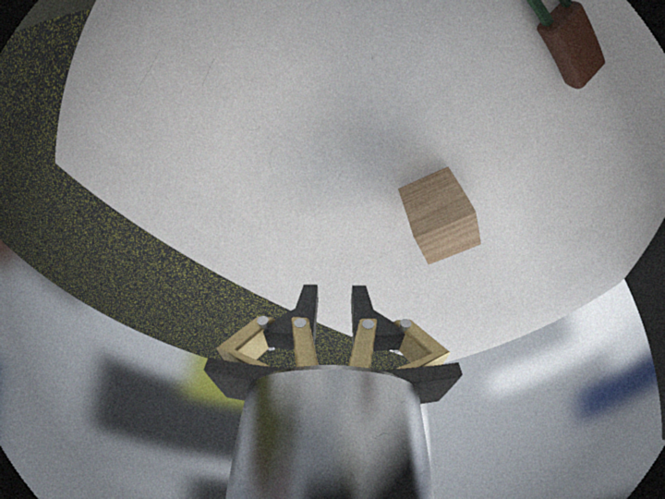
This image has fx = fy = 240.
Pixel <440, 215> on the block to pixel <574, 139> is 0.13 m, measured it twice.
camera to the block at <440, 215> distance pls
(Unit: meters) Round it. 0.11
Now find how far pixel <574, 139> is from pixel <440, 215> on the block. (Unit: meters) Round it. 0.13
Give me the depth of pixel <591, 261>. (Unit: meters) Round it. 0.22
